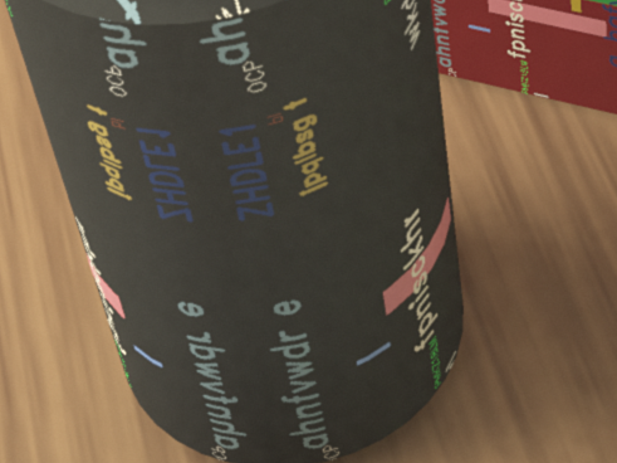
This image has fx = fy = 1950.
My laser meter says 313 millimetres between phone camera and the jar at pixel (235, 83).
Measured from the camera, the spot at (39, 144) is 473 millimetres away.
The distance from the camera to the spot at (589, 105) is 456 millimetres.
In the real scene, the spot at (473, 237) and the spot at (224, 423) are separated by 82 millimetres, point to point.
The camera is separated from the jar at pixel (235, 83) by 313 millimetres.
